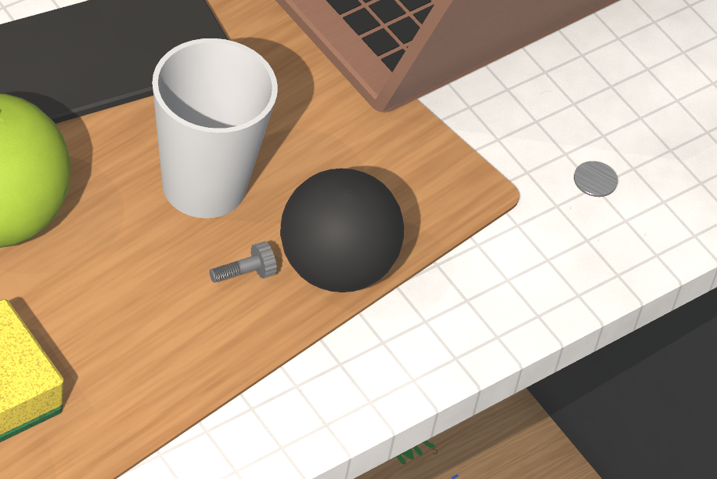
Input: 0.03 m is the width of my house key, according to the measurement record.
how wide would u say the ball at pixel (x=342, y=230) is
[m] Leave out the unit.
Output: 0.07
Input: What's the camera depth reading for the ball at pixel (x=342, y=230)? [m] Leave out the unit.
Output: 1.33
